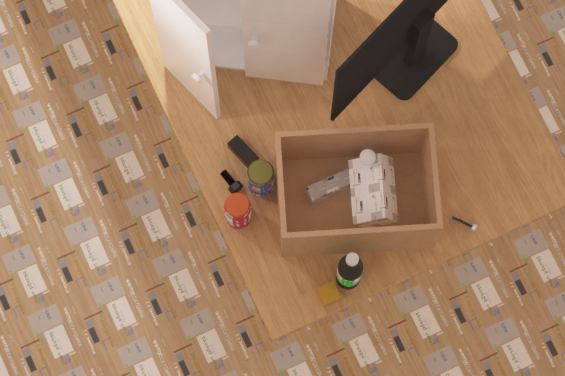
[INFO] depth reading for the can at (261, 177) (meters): 3.79
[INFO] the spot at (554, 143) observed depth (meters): 3.94
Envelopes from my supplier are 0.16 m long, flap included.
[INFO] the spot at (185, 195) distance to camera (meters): 4.68
